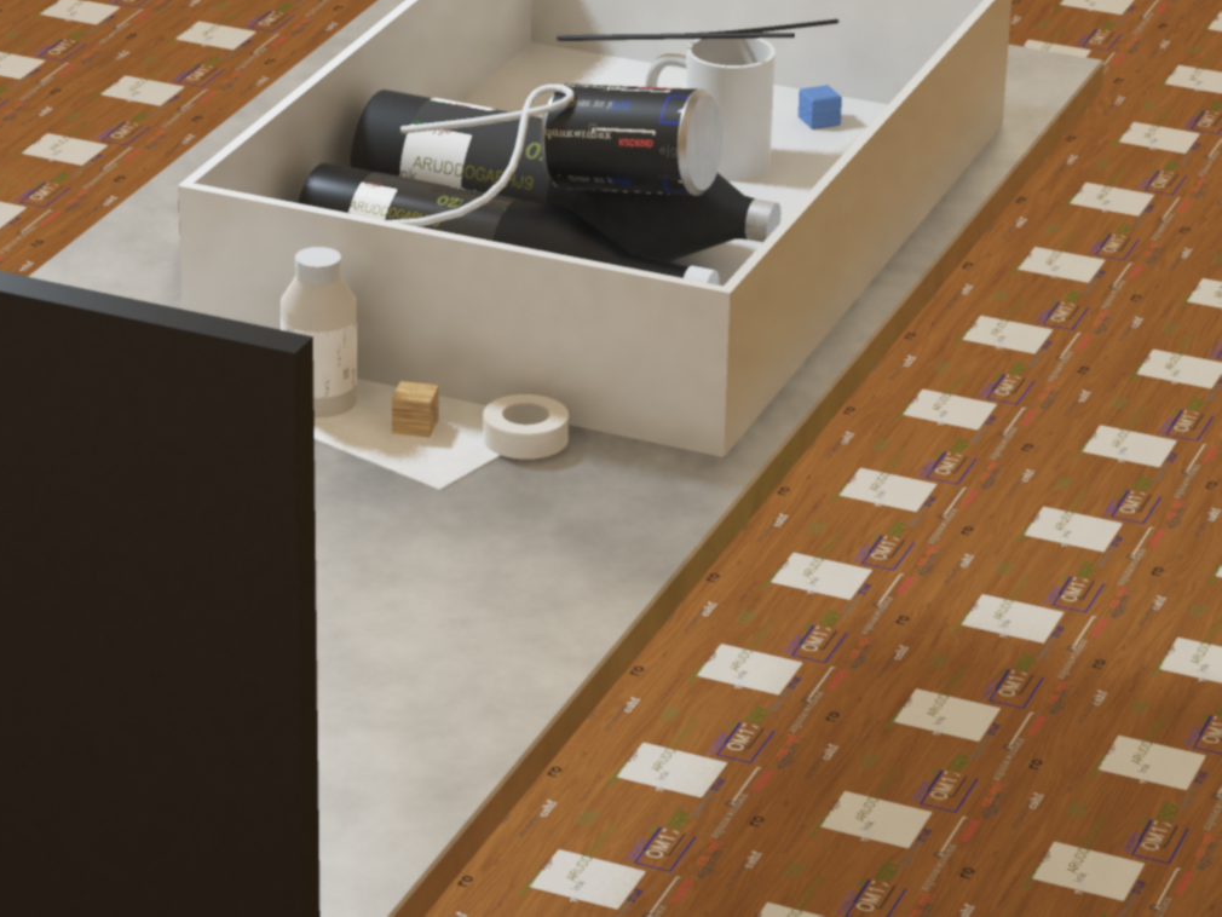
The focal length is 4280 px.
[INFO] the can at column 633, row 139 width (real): 0.07 m.
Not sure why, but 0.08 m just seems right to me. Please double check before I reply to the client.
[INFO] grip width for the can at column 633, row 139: 0.07 m.
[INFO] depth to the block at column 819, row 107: 3.28 m.
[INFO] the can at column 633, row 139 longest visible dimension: 0.13 m.
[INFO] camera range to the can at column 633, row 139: 2.95 m.
